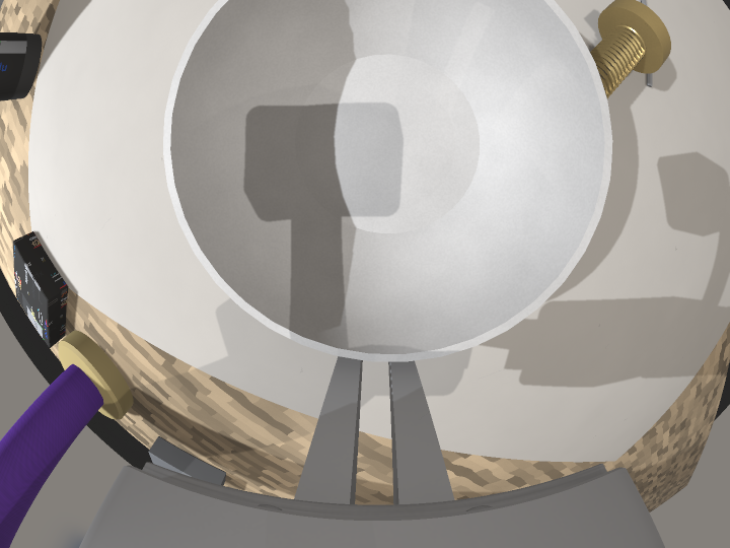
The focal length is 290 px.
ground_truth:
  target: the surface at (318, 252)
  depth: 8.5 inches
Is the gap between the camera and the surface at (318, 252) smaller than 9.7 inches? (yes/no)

Yes.

